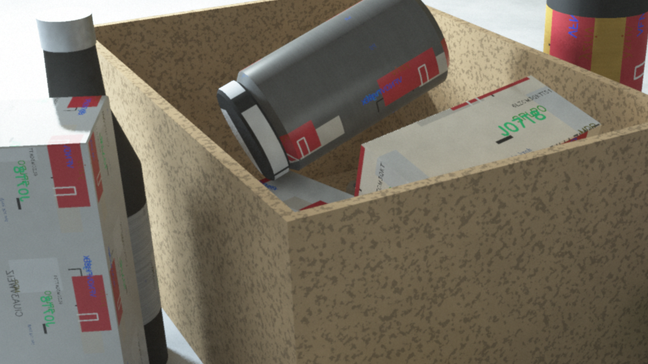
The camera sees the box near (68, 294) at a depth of 50.3 cm.
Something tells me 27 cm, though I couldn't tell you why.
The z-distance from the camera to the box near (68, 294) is 50.3 cm.
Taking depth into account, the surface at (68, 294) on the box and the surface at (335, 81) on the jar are 22.4 cm apart.
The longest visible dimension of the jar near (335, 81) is 15.4 cm.
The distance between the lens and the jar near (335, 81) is 63.2 cm.
